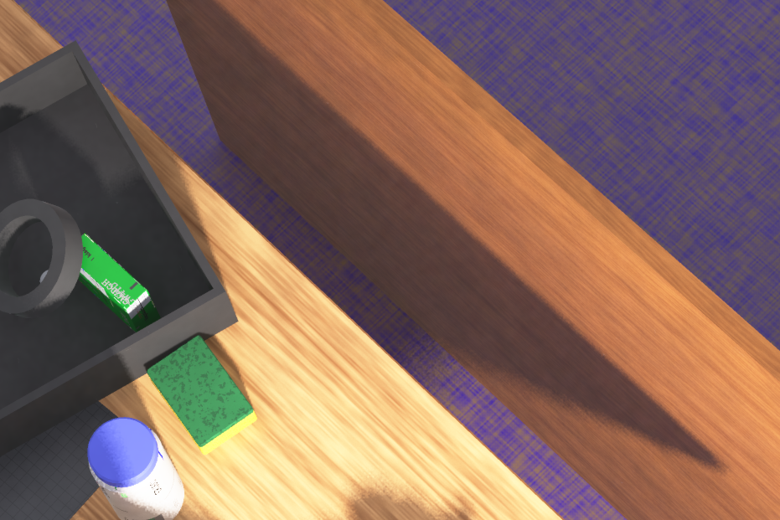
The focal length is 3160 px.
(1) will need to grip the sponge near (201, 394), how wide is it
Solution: approx. 0.06 meters
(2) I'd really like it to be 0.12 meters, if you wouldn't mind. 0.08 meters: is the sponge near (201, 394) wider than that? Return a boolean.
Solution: false
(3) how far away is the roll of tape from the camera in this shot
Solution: approx. 2.87 meters
